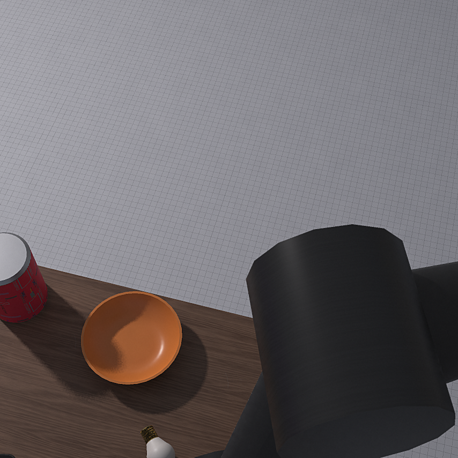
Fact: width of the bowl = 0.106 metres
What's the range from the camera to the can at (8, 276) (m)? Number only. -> 0.79
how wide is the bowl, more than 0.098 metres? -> Yes
